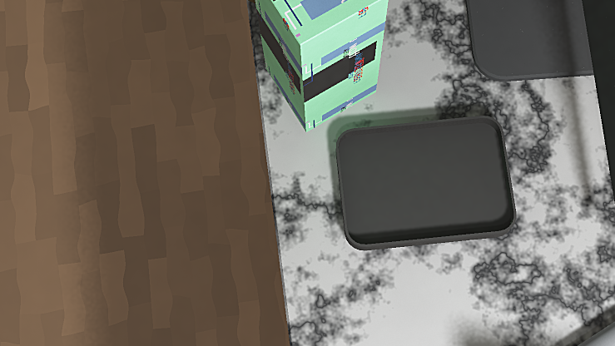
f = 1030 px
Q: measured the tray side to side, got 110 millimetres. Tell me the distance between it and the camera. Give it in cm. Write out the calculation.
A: True span = 11.0 cm (from the question)
Edges: (340, 191), (509, 174)
Span in pixels = sqrt((509 - 340)**2 + (191 - 174)**2) = 170 px
Distance = focal length * true span / span in pixels = 1030 * 11.0 / 170 = 66.6 cm
